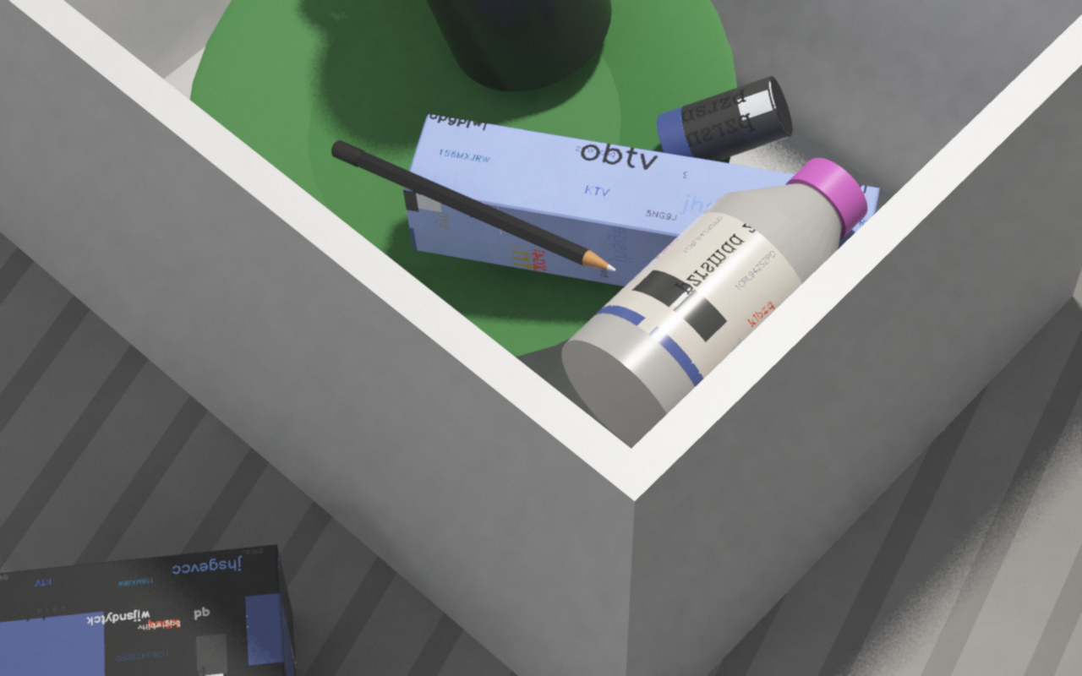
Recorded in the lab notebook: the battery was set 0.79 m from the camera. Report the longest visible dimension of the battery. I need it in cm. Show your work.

Depth = 79.0 cm (as stated)
Opposite edges: (662, 146), (786, 104)
Size in the image = √((786 - 662)² + (146 - 104)²) = 131 px
Focal length ≈ 2370 px
True size = depth × size in the image / focal length = 79.0 × 131 / 2370 = 4.4 cm
